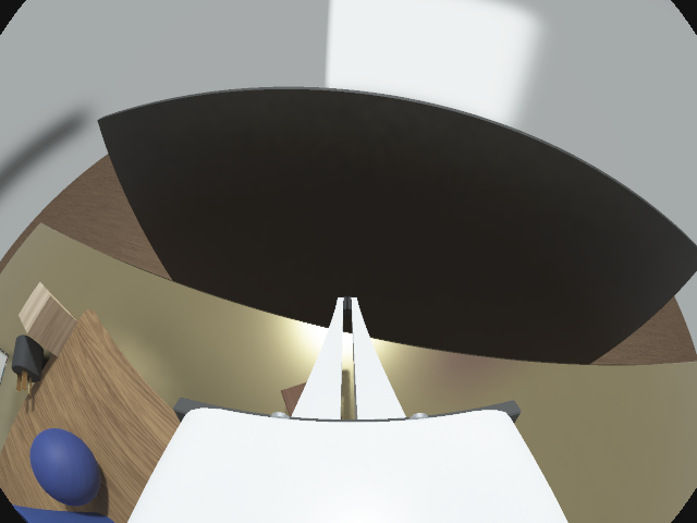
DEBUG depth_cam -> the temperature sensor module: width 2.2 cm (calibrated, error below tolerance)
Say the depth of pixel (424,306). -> Estimated at 54.5 cm.
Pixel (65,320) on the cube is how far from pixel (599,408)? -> Roughly 51 cm.
